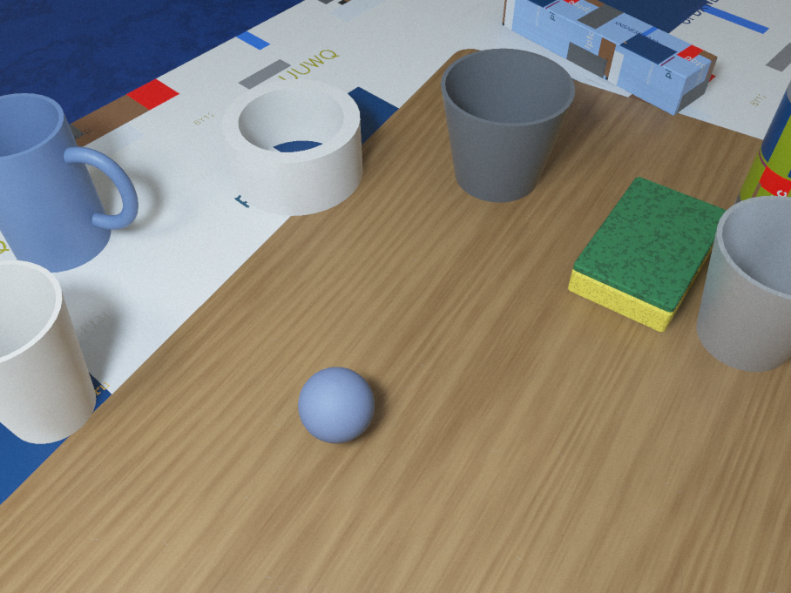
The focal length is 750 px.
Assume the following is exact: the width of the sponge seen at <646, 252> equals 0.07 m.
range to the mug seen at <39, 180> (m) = 0.47
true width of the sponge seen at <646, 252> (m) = 0.07
